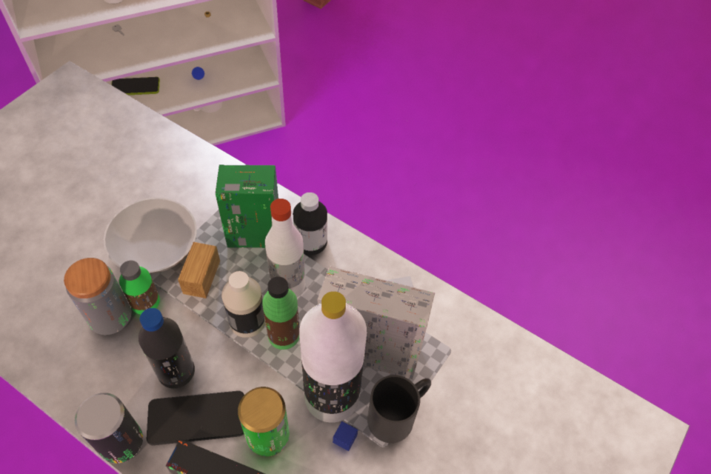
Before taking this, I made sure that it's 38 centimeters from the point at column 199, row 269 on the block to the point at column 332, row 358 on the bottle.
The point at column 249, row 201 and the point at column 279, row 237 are 11 centimeters apart.
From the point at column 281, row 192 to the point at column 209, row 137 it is 102 centimeters.
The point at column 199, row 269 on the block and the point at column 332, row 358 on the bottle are 38 centimeters apart.
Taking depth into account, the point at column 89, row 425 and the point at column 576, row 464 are 71 centimeters apart.
